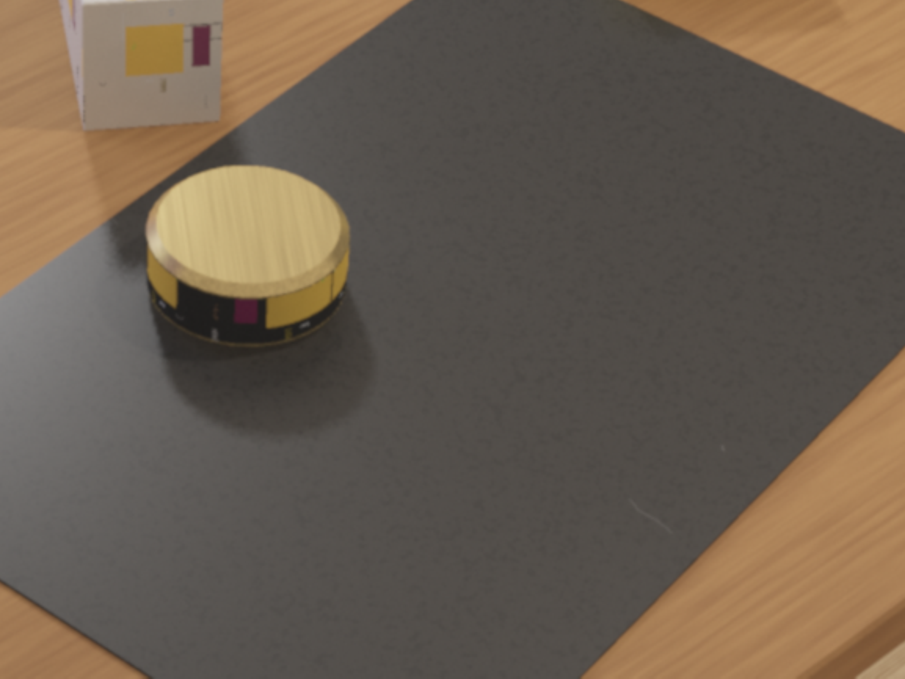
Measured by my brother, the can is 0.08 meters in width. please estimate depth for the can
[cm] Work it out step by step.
Actual size = 8.0 cm (from the question)
Edges: (146, 256), (347, 256)
Size in pixels = 347 − 146 = 201 px
Focal length ≈ 2940 px
Depth = focal length × actual size ÷ size in pixels = 2940 × 8.0 ÷ 201 = 117.0 cm
